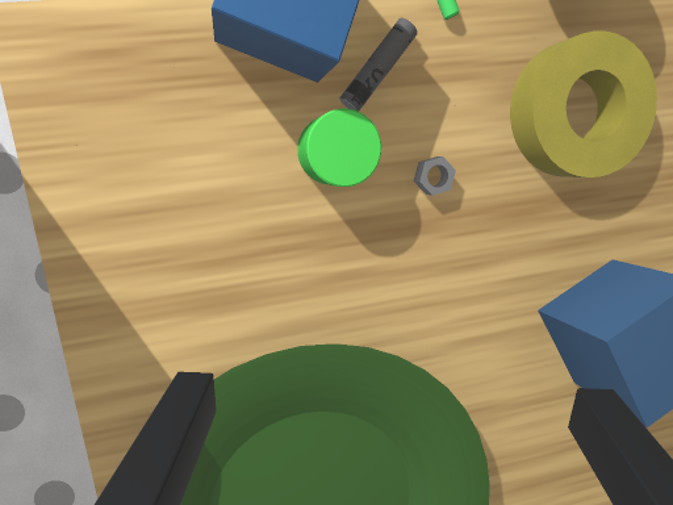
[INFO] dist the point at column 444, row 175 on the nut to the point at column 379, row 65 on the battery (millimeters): 59
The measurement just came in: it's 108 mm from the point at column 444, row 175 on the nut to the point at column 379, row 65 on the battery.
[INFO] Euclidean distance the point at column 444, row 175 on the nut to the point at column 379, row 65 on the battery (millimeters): 108
